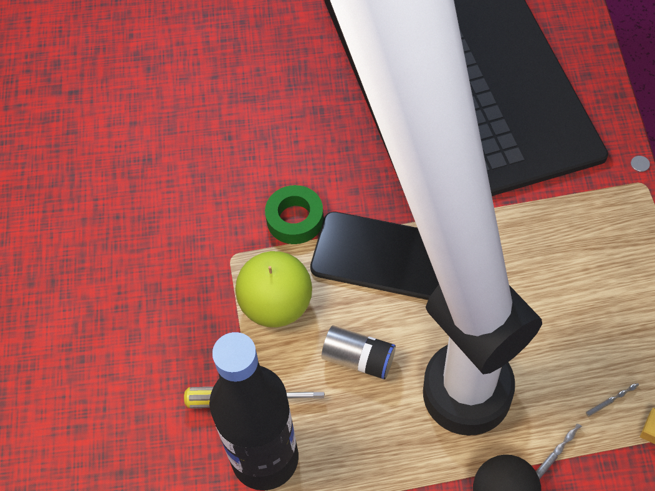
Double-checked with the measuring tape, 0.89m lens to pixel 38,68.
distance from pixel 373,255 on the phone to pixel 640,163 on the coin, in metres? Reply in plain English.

In the real scene, pixel 373,255 on the phone and pixel 640,163 on the coin are separated by 0.229m, point to point.

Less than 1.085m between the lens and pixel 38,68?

yes

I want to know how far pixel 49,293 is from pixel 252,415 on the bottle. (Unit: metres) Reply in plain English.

Taking depth into account, pixel 252,415 on the bottle and pixel 49,293 are 0.258m apart.

